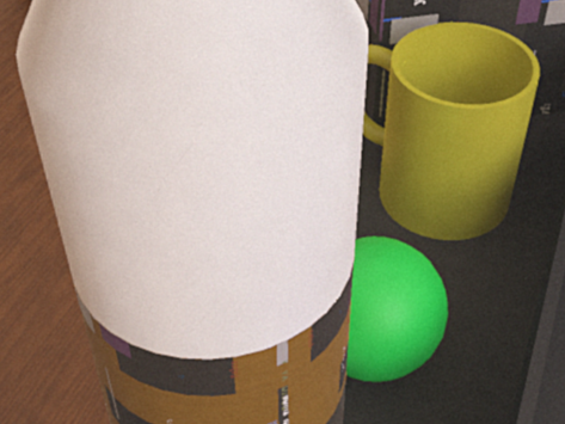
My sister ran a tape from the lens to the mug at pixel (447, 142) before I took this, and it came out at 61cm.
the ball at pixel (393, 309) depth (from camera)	52.5cm
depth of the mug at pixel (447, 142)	61cm
